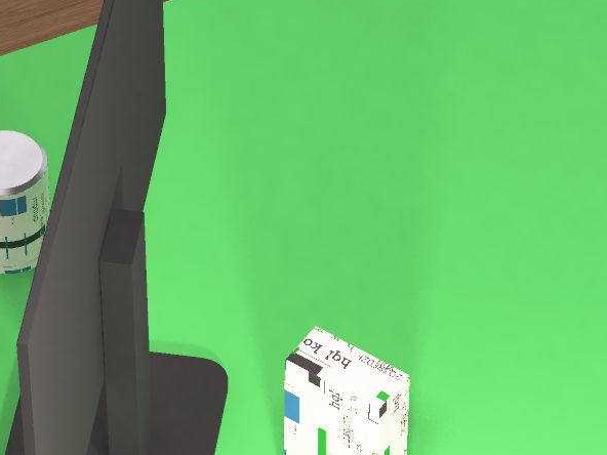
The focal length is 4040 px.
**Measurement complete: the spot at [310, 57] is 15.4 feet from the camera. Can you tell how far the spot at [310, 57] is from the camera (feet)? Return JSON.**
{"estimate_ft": 15.4}

